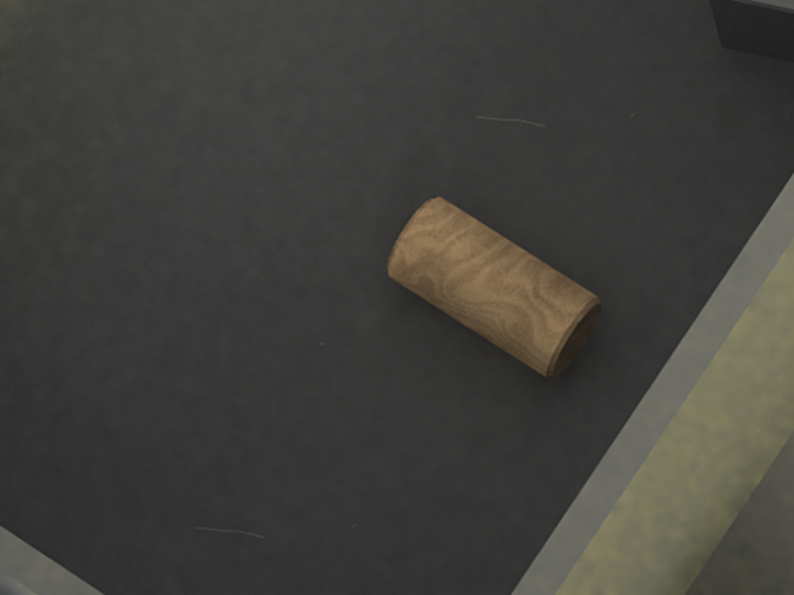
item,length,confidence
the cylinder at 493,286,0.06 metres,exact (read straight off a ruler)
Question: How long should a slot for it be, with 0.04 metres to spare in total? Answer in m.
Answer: It works out to 0.1 metres.

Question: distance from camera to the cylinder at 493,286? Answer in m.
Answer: The camera is 1.52 metres from the cylinder at 493,286.

